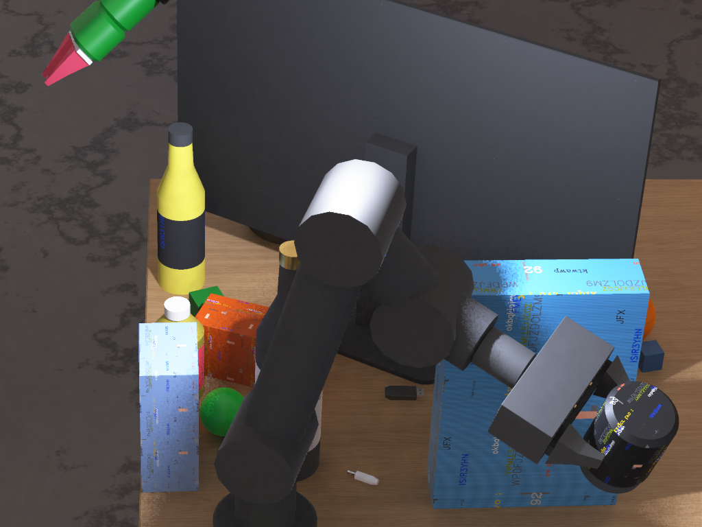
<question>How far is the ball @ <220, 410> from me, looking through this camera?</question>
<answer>About 7.7 feet.</answer>
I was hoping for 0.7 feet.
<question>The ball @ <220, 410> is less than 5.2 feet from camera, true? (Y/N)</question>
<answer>N.</answer>
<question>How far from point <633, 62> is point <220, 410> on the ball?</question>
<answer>About 9.4 feet.</answer>
